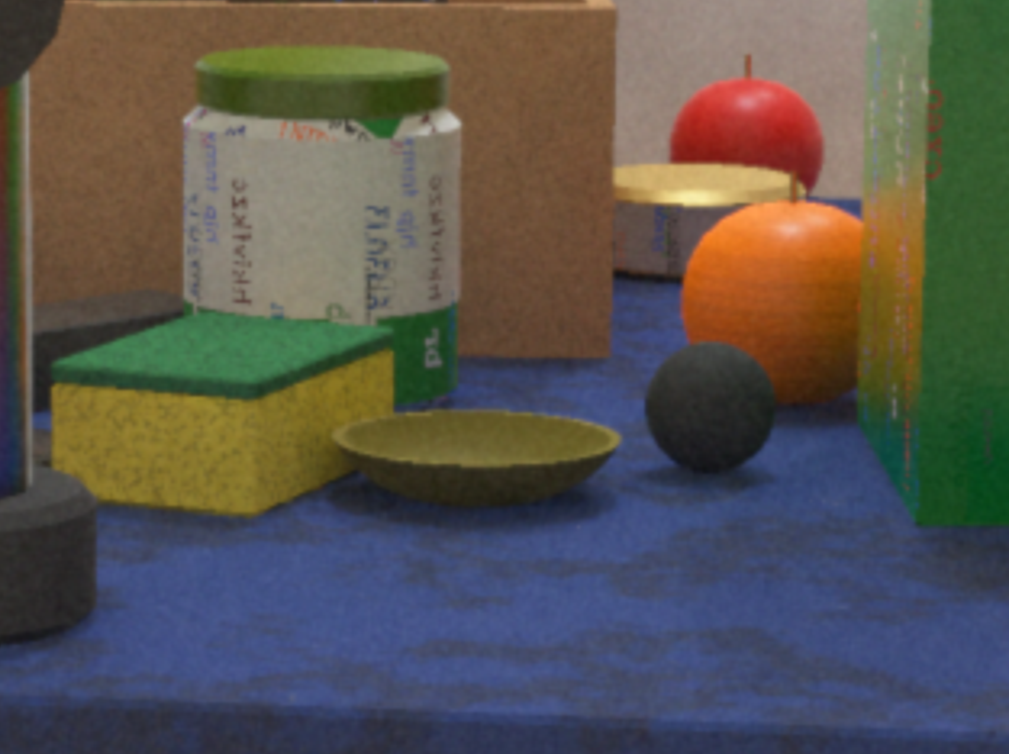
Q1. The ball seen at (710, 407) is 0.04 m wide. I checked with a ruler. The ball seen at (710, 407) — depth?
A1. 1.51 m

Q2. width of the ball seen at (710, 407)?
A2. 0.04 m

